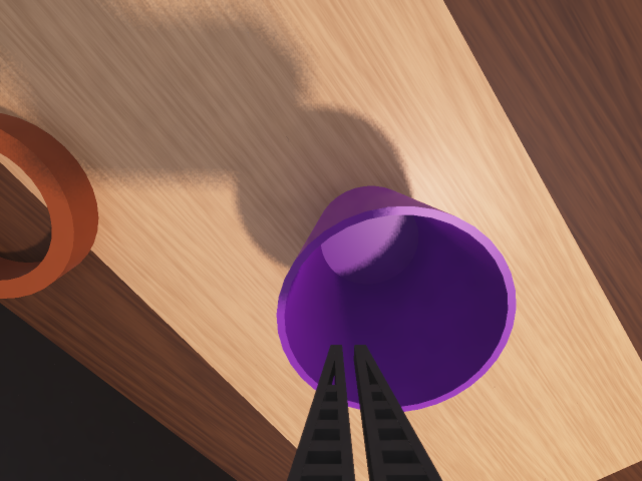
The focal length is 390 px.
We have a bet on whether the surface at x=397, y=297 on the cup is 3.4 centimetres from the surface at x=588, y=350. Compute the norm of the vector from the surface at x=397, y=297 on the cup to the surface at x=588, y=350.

My estimate is 14.6 centimetres.

